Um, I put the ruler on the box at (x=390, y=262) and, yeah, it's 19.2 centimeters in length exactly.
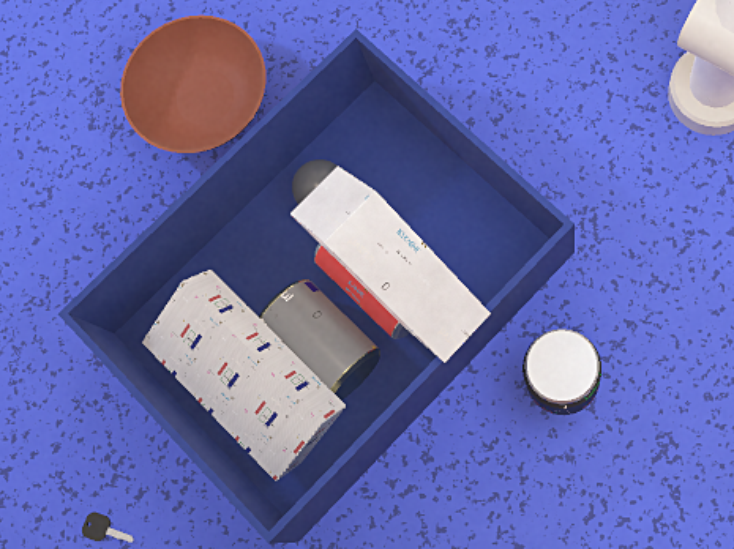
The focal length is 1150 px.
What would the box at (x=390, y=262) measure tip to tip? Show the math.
Actual size = 19.2 cm (your figure)
There's nothing to calculate: the length is 19.2 cm.
